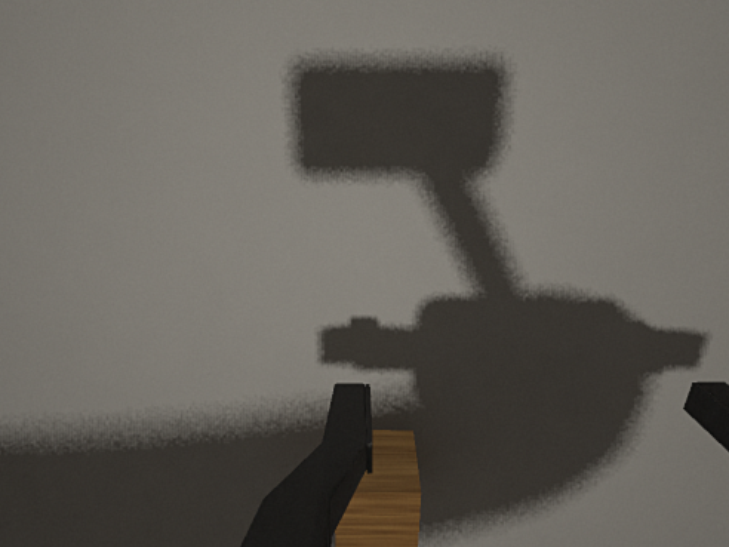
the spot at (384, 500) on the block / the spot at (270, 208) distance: 0.12 m.
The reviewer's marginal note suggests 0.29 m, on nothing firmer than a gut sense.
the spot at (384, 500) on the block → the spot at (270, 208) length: 0.12 m.
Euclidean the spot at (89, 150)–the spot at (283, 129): 0.07 m.
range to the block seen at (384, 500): 0.17 m.
